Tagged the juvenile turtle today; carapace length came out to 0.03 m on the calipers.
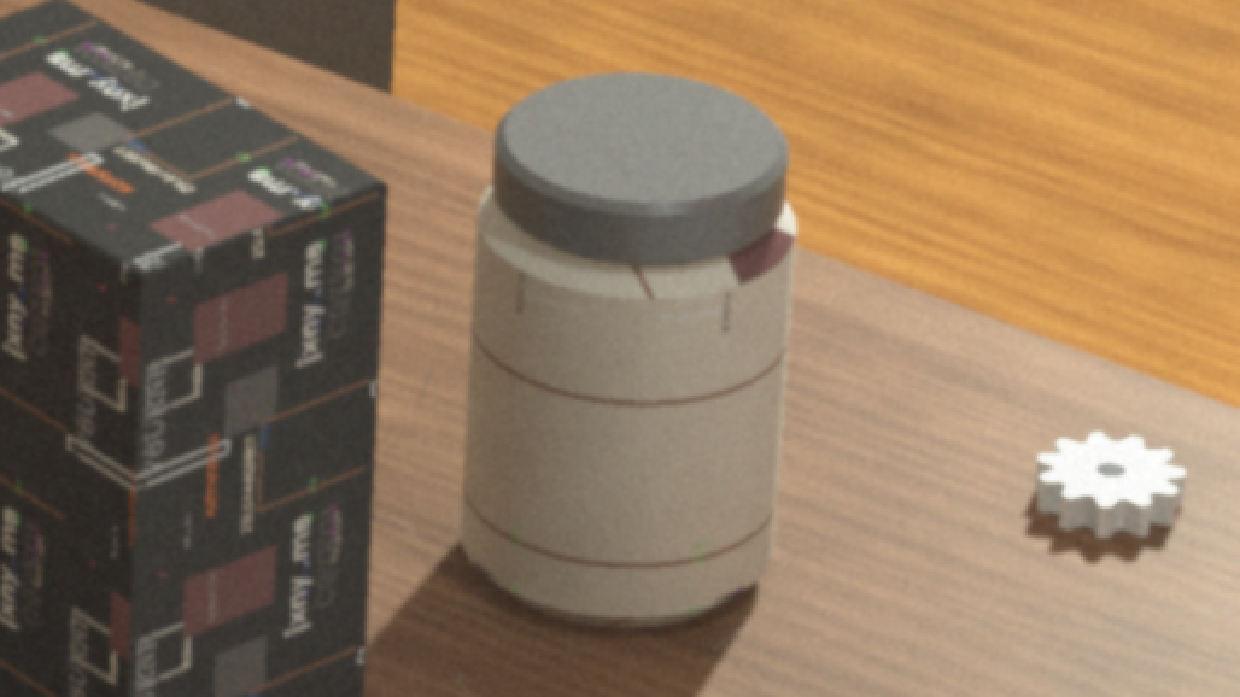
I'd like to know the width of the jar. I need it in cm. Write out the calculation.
Depth ≈ 204.6 cm
Edge pixels: (472, 341), (785, 358)
Apparent size = sqrt((785 - 472)^2 + (358 - 341)^2) = 313 px
Focal length ≈ 9850 px
Physical size = depth * apparent size / focal length = 204.6 * 313 / 9850 = 6.5 cm
